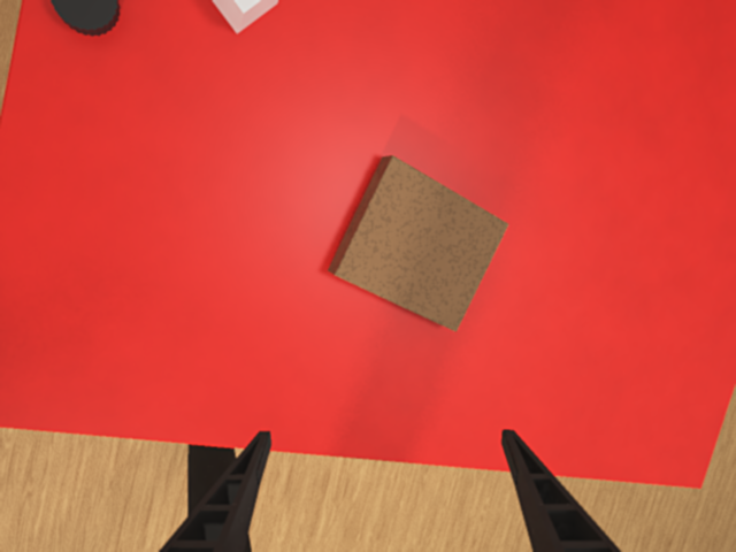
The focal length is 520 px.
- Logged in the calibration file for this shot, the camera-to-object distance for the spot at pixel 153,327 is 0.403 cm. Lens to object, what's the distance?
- I think there's been a mix-up: it looks like 0.403 meters, not 0.403 cm.
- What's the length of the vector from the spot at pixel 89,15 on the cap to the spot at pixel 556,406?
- Roughly 0.529 meters
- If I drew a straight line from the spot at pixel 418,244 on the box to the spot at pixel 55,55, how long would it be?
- Roughly 0.294 meters
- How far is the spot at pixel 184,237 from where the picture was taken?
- Roughly 0.399 meters
